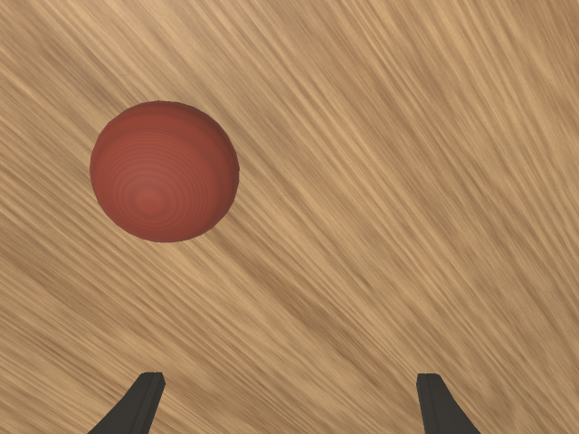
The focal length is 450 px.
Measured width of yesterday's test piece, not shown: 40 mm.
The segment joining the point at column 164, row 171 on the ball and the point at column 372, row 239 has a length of 82 mm.
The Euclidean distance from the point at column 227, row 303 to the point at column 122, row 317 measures 41 mm.
